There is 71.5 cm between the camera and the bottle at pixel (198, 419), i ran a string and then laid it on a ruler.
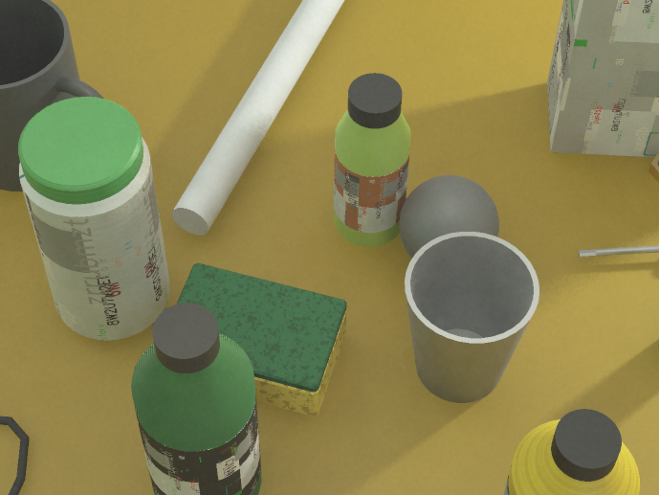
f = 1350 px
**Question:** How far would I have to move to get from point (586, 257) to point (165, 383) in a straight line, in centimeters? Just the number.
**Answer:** 35.3

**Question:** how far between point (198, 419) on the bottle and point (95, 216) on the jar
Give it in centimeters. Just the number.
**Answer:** 14.2

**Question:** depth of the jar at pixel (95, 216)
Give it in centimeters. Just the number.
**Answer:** 77.7

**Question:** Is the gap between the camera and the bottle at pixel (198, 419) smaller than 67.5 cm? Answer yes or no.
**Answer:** no

